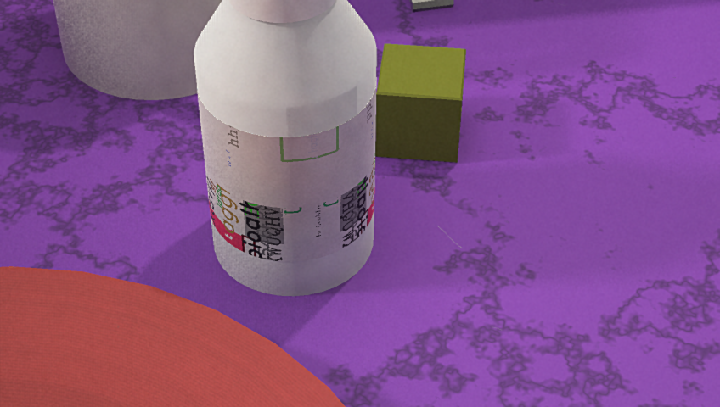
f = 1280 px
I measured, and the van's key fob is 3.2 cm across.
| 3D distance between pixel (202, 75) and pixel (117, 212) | 8.5 cm. |
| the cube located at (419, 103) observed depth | 41.7 cm. |
